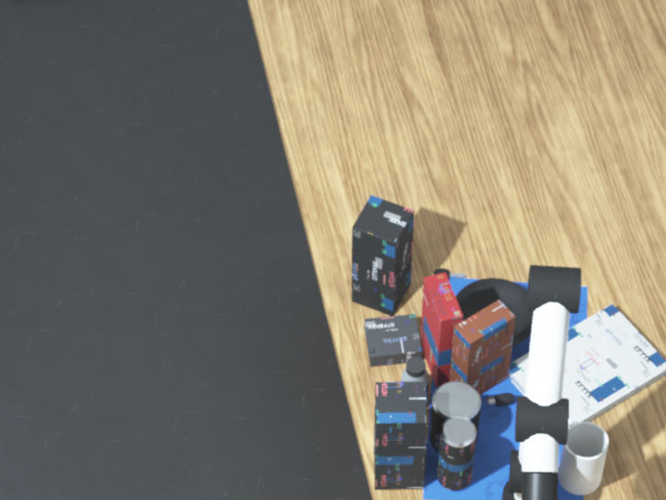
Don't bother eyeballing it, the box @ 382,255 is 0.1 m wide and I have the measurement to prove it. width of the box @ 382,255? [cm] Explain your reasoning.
Real size ≈ 10.0 cm (as stated)
No estimate is needed, so the answer is 10.0 cm.
